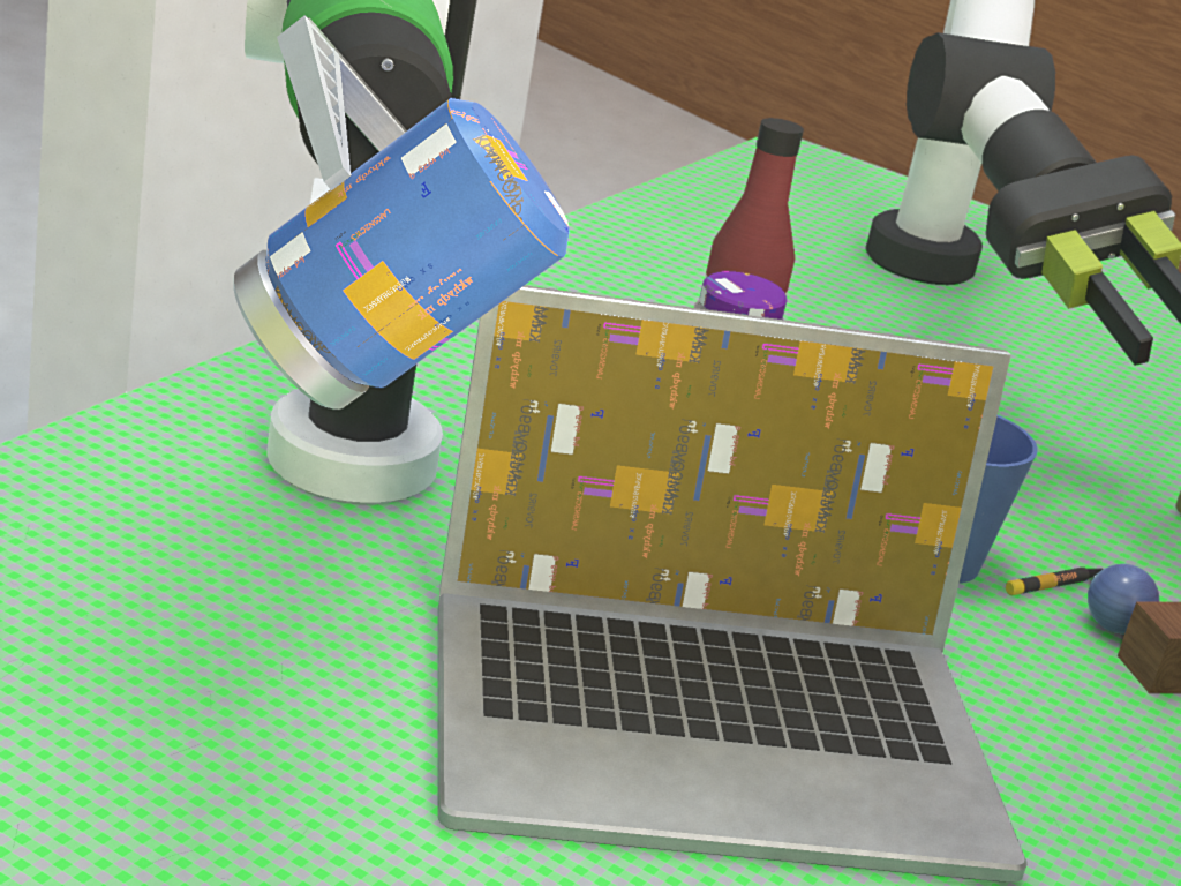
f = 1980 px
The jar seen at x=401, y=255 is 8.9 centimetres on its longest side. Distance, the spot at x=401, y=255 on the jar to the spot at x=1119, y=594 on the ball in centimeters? I get 55.3 cm.
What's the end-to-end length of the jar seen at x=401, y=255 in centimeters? You said it's 8.9 cm.
